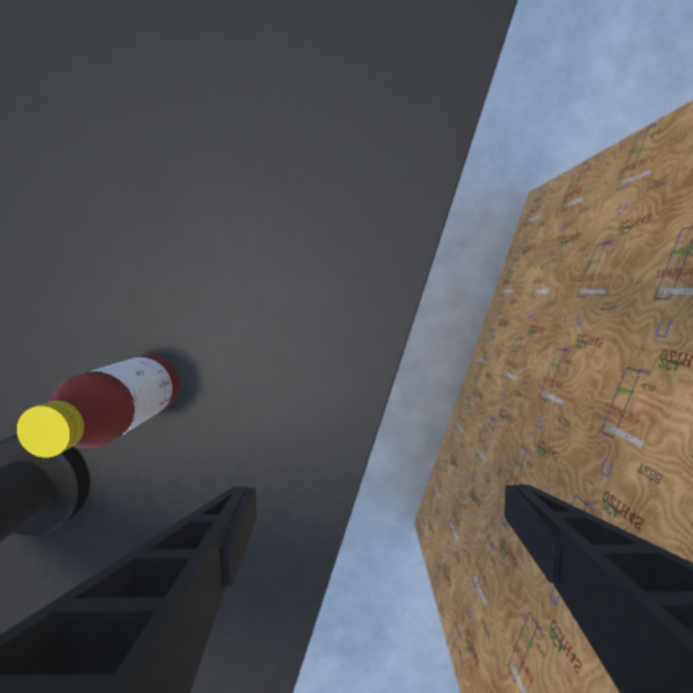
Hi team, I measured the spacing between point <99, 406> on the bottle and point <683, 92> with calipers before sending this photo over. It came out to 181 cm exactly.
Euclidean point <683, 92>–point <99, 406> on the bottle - 181 cm
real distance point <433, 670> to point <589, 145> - 195 cm
